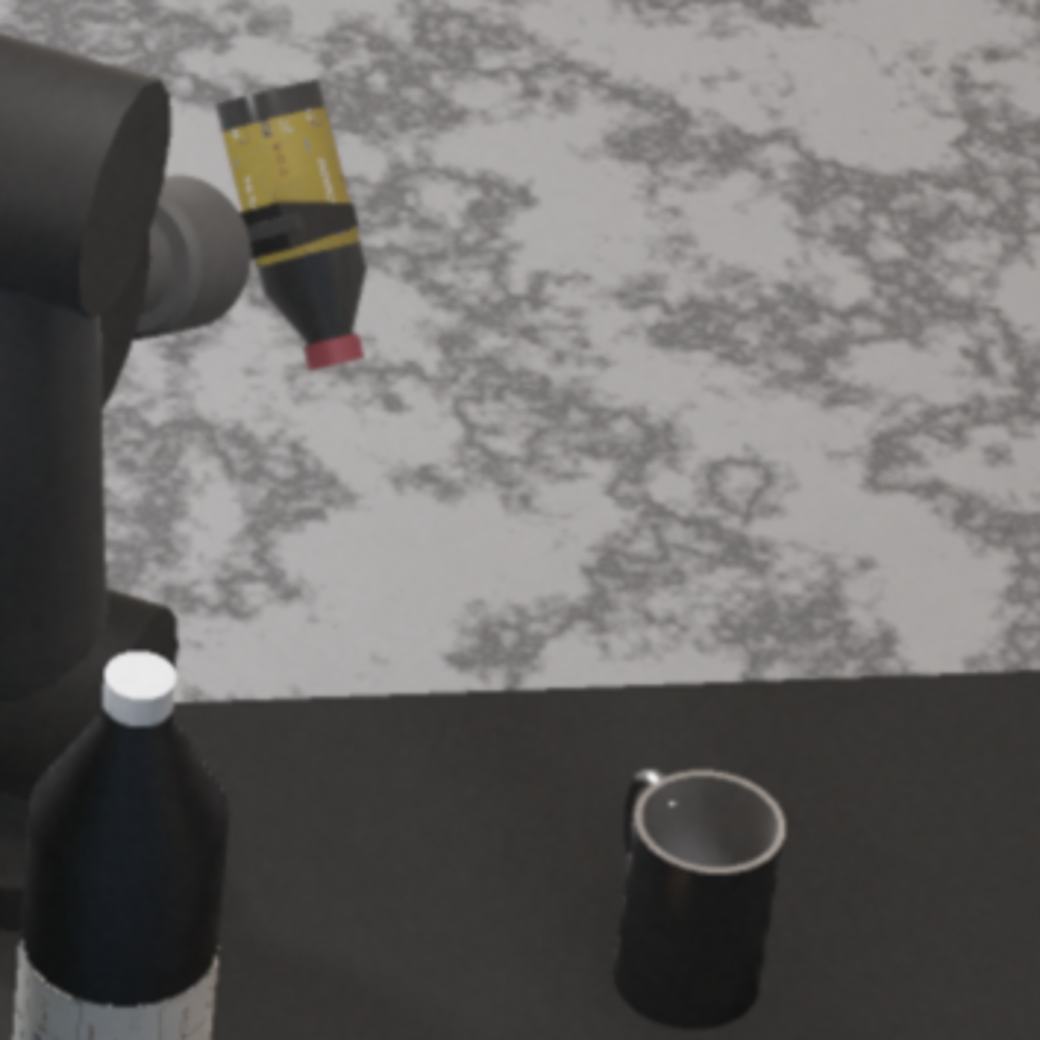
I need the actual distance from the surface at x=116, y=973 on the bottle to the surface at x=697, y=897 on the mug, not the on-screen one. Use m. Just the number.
0.33

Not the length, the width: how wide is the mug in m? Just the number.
0.07

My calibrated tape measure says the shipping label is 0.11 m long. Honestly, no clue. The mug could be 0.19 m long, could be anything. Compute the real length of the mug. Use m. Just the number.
0.12

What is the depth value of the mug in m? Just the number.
3.3

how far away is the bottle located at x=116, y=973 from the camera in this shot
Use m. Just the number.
3.09

